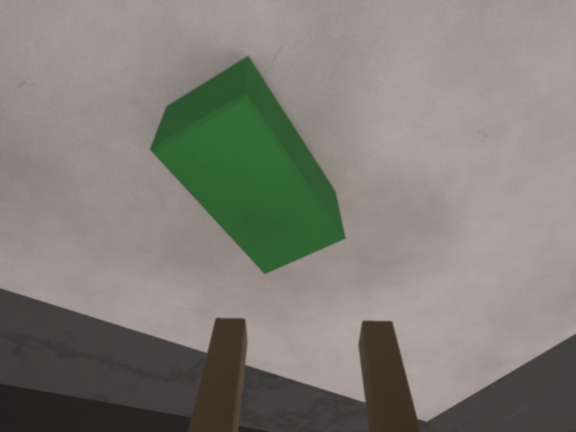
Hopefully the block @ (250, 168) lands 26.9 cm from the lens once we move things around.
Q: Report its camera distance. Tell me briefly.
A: The depth is 13.7 cm.
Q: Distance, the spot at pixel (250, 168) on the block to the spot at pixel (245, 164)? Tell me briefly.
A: About 0.2 cm apart.
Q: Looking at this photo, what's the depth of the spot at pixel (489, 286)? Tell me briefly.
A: Maybe 22.6 cm.
